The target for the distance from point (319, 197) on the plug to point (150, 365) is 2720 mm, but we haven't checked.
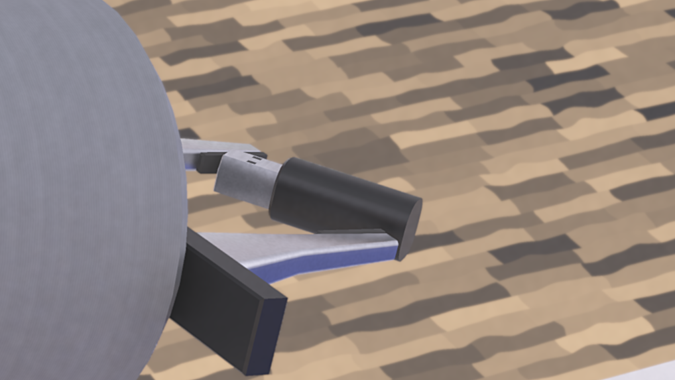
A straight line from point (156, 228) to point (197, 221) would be 2275 mm long.
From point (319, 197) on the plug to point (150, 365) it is 2001 mm.
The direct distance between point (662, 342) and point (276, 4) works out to 760 mm.
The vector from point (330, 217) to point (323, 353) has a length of 2014 mm.
